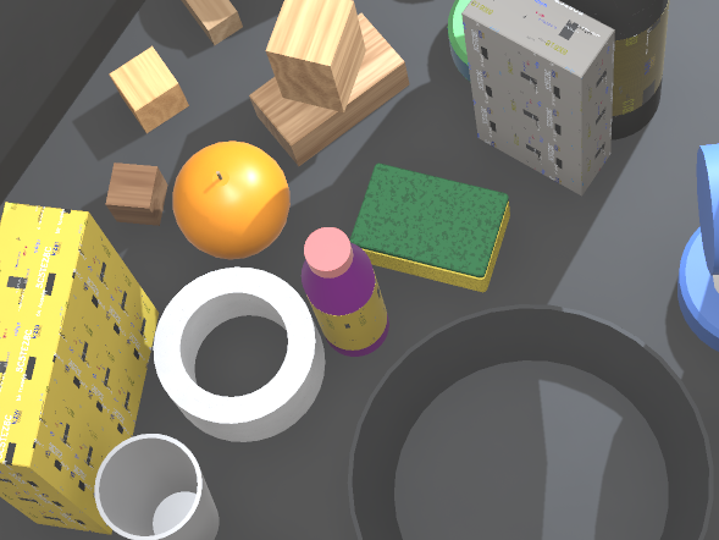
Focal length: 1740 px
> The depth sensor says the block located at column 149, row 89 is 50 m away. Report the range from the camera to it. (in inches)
Roughly 50 inches. The 50 m figure must have the wrong number or unit.
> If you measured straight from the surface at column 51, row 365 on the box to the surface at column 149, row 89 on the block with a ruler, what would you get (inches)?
12 inches
